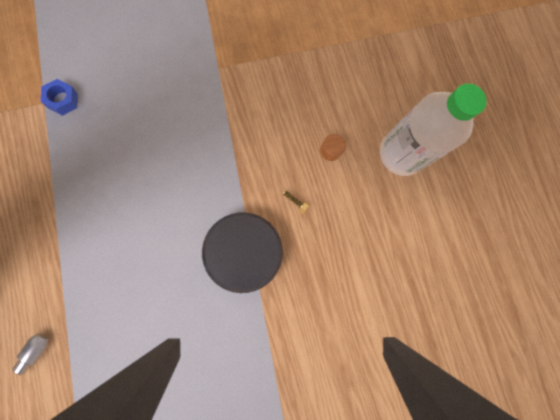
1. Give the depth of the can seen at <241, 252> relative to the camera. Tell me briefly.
Maybe 39.2 cm.
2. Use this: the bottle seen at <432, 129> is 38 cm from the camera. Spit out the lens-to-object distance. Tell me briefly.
Using the given value, 38 cm.
